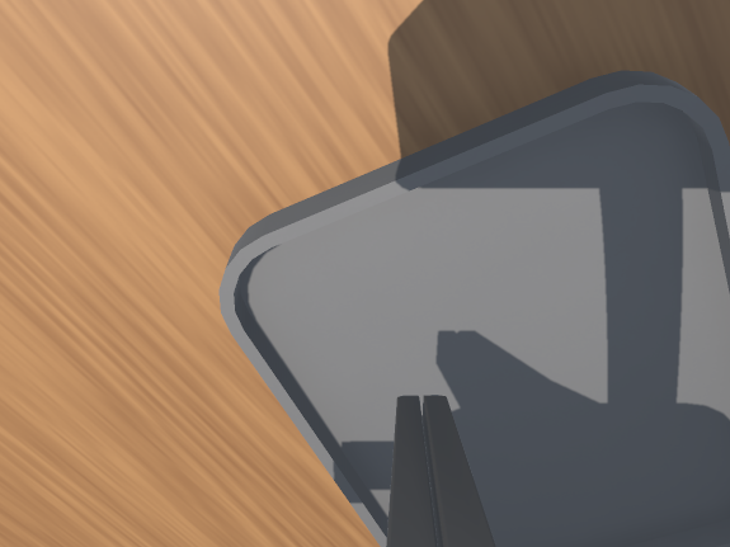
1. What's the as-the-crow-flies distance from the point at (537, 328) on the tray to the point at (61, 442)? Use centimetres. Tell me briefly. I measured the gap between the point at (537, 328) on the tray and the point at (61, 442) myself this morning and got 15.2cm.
Straight line: 15.2 centimetres.
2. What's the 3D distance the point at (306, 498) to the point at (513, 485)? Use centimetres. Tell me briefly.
6.9 centimetres
